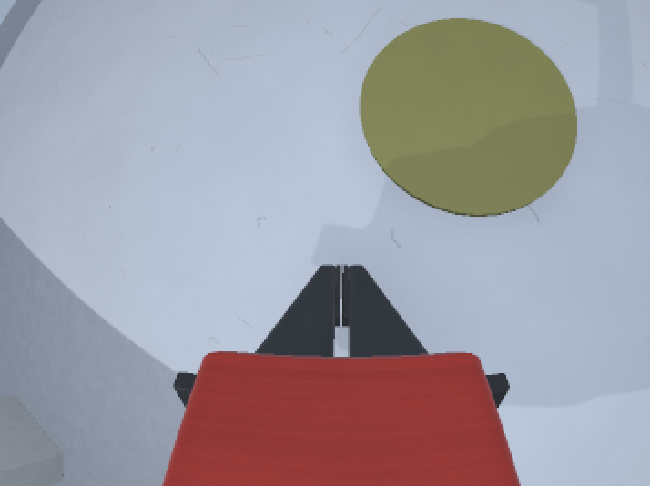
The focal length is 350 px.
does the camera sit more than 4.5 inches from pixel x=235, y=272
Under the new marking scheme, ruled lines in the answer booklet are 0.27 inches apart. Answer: Yes
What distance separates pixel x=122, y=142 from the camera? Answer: 7.1 inches
